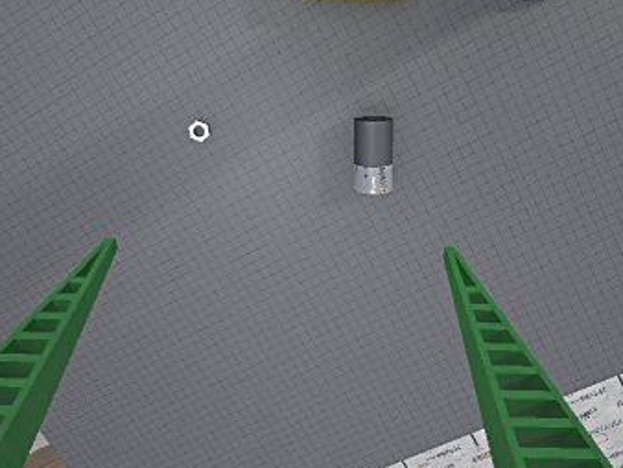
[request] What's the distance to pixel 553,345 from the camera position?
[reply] Roughly 46cm
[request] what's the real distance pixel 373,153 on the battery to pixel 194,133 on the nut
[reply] Roughly 16cm
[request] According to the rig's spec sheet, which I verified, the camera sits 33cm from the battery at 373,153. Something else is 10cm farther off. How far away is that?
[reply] 43cm
